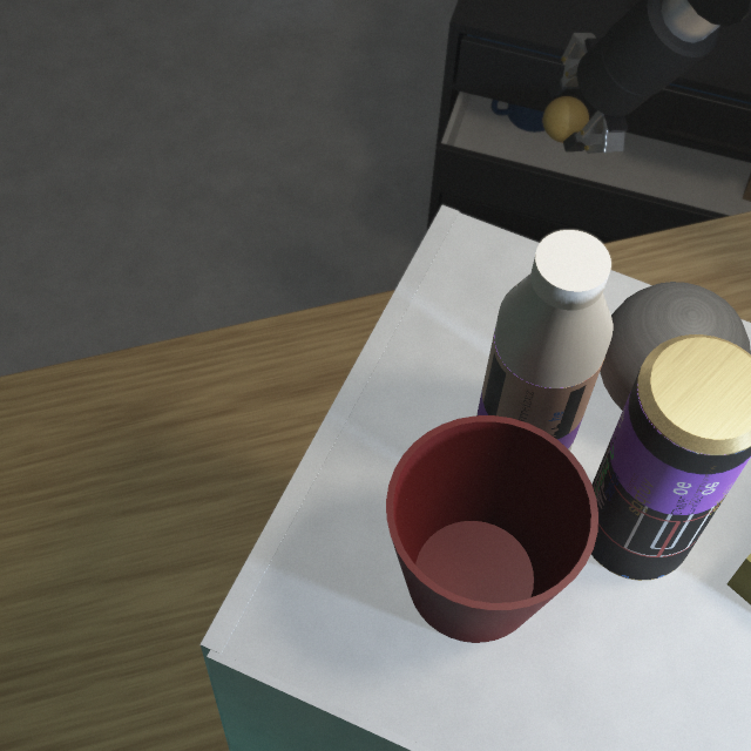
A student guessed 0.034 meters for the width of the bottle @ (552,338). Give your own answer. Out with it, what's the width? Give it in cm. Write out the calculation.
Depth ~ 50.8 cm
Edges: (499, 312), (606, 351)
Size in pixels = sqrt((606 - 499)**2 + (351 - 312)**2) = 114 px
Focal length ~ 1220 px
Real size = depth * size in pixels / focal length = 50.8 * 114 / 1220 = 4.7 cm
